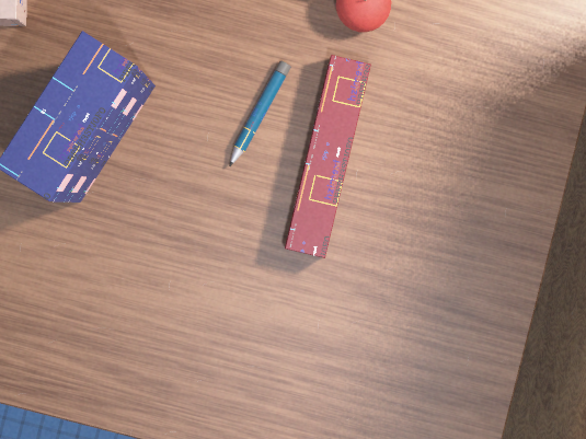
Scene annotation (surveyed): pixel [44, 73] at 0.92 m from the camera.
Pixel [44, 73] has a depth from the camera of 0.92 m.
